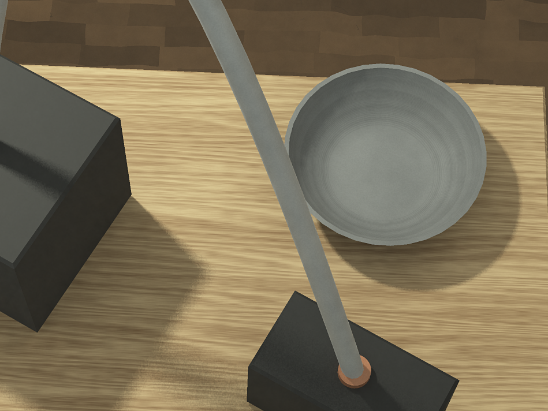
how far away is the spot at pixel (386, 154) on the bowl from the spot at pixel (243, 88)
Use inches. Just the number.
12.2
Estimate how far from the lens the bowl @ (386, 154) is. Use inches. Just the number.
37.3
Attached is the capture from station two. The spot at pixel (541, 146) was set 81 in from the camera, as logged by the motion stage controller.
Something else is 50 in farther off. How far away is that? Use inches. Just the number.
131
